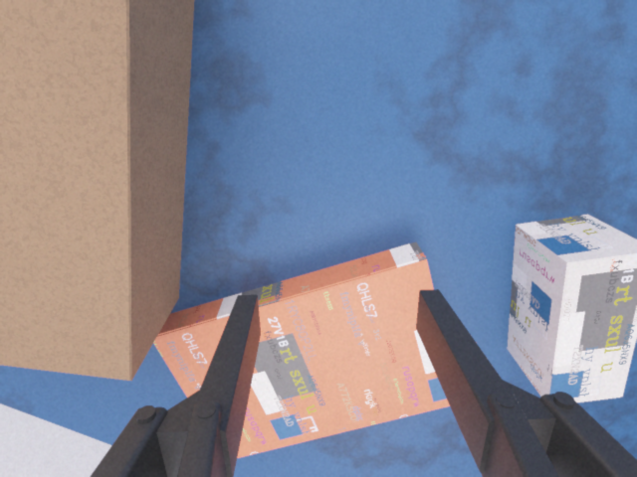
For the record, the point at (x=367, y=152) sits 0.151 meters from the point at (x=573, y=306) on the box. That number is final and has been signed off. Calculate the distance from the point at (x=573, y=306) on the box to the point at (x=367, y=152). 0.151 meters.
